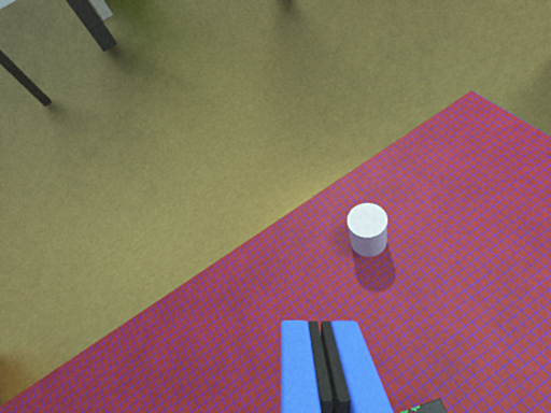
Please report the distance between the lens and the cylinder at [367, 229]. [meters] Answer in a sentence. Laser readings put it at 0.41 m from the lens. The distance between the lens and the cylinder at [367, 229] is 0.41 m.
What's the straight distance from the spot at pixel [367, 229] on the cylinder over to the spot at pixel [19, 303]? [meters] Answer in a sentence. The straight-line distance between the spot at pixel [367, 229] on the cylinder and the spot at pixel [19, 303] is 1.664 m.
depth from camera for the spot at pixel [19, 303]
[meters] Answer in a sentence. The z-distance from the camera to the spot at pixel [19, 303] is 1.507 m.
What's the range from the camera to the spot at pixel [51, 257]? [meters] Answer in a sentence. In camera coordinates, the spot at pixel [51, 257] has a depth of 1.599 m.
